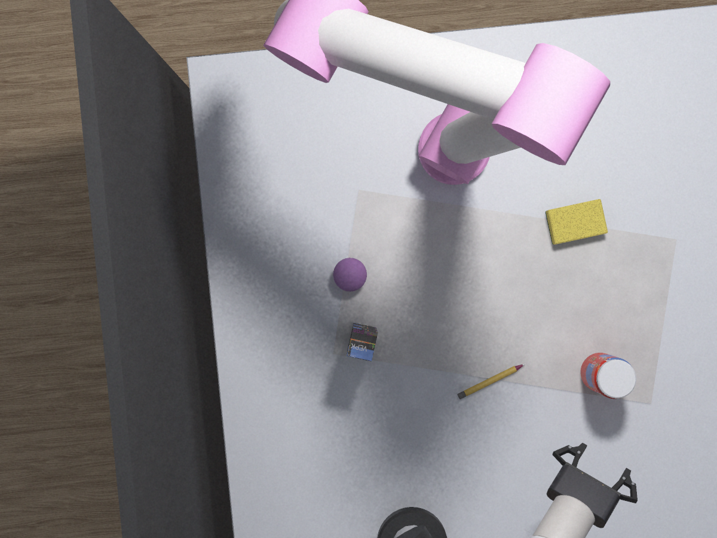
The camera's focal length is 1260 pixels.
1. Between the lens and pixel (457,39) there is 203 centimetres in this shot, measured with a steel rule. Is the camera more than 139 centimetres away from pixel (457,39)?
yes
